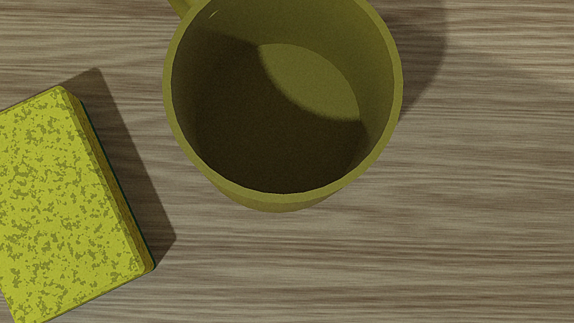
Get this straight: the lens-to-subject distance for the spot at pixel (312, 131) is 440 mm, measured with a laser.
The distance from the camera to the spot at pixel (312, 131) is 440 mm.
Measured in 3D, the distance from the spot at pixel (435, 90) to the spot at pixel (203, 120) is 146 mm.
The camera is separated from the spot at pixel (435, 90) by 451 mm.
